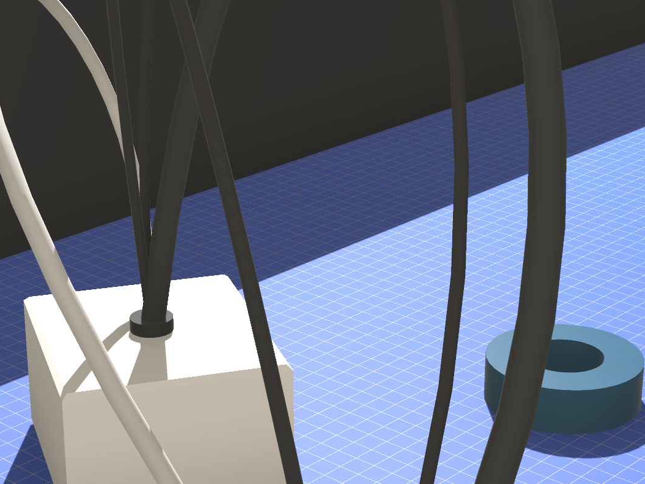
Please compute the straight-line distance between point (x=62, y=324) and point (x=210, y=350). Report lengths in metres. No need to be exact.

0.06 meters.

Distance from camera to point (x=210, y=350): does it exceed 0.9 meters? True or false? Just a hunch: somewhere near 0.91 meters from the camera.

False.

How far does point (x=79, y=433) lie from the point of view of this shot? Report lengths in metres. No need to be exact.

0.57 meters.

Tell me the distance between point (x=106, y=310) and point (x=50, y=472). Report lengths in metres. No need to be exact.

0.06 meters.

